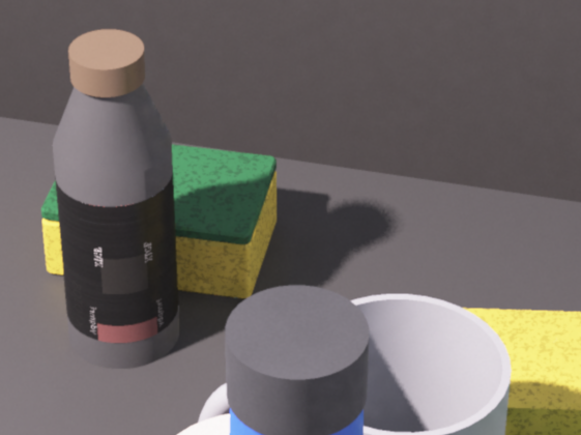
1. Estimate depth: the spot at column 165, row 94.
about 127 centimetres
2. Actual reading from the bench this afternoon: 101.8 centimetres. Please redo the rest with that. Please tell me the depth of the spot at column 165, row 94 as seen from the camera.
101.8 centimetres
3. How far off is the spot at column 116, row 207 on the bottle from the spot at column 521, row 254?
about 17.3 centimetres
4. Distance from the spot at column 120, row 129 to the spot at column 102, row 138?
about 0.7 centimetres
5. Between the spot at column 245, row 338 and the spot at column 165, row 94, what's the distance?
about 70.5 centimetres
